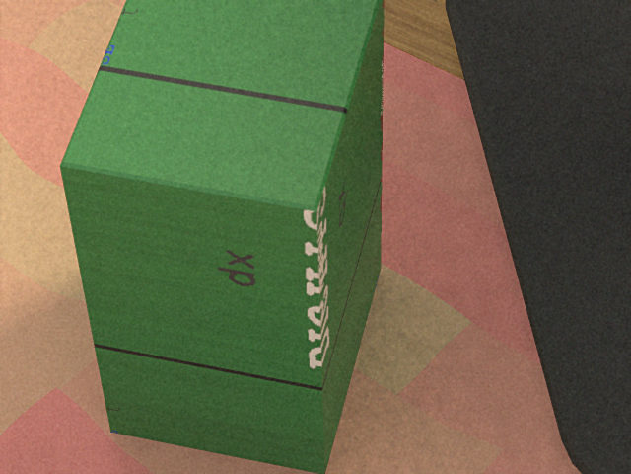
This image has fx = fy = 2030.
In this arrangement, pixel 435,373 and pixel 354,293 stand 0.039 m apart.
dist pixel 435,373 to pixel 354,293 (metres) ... 0.039
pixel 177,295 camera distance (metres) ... 0.46
